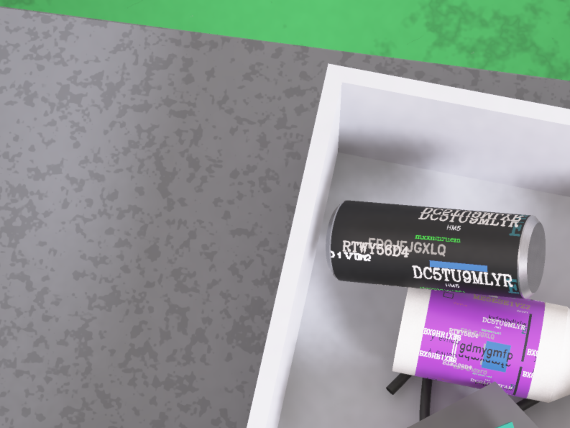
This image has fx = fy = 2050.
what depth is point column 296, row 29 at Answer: 2.36 m.
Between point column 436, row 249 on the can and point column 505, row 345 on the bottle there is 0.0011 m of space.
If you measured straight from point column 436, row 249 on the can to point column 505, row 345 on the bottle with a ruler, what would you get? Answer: It looks closer to 0.08 m, so I'd double-check that 0.0011 m.
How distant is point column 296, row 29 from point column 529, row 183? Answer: 0.97 m.
